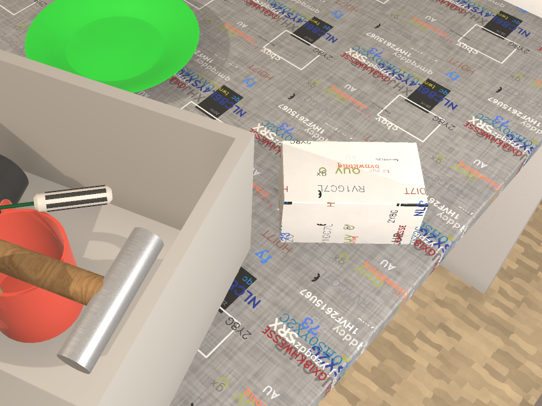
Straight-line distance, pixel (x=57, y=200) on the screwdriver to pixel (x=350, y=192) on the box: 26.7 centimeters.
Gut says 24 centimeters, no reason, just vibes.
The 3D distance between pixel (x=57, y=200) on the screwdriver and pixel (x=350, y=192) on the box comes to 26.7 centimeters.
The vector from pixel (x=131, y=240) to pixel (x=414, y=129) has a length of 40.2 centimeters.
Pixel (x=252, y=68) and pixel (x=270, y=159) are 14.7 centimeters apart.
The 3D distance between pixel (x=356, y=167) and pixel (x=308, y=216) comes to 6.6 centimeters.
